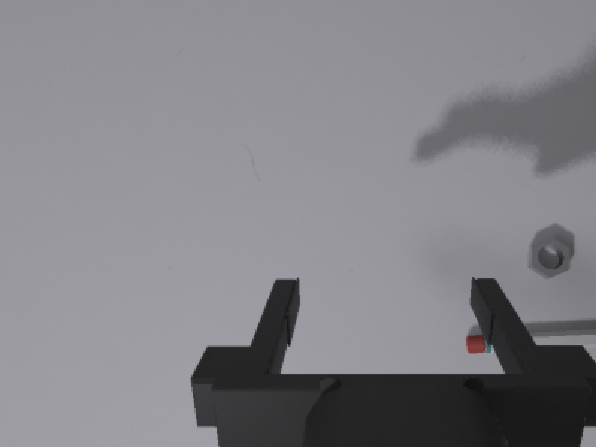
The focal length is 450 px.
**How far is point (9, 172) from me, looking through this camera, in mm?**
357mm.

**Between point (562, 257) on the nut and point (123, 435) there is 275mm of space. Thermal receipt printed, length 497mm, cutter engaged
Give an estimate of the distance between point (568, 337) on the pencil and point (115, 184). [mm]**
298mm.

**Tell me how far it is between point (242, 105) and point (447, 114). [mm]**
138mm.

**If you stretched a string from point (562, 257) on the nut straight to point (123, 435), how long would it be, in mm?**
275mm.

